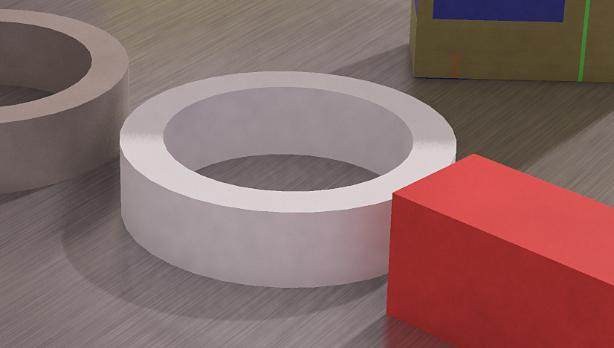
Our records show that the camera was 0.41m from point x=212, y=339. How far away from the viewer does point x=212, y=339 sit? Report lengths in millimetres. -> 410 millimetres.
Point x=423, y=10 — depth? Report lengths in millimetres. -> 541 millimetres.
